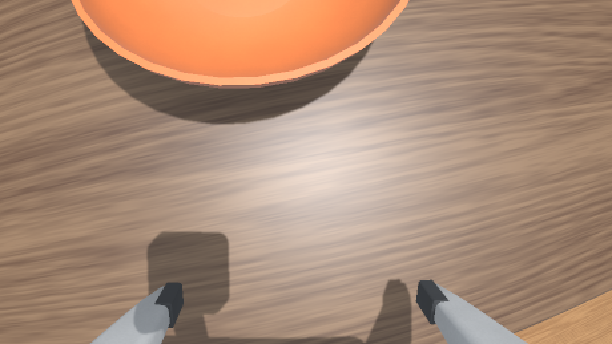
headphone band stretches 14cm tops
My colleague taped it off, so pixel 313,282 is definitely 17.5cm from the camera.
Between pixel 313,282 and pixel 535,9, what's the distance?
Approx. 18.3cm.
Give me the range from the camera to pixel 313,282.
17.5cm.
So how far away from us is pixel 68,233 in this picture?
Approx. 16.6cm.
